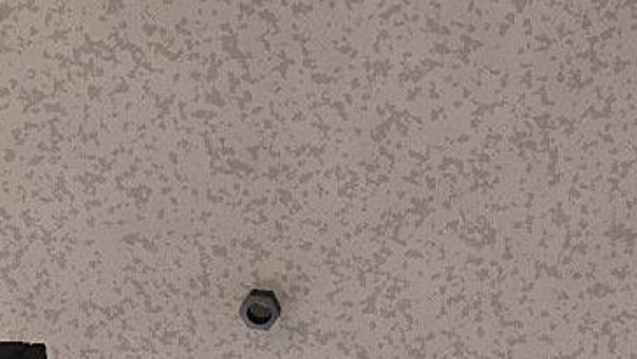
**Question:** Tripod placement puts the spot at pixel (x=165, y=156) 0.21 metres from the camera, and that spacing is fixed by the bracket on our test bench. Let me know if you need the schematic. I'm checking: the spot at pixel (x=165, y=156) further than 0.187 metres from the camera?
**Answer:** yes

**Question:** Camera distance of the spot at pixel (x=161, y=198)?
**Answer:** roughly 0.213 metres

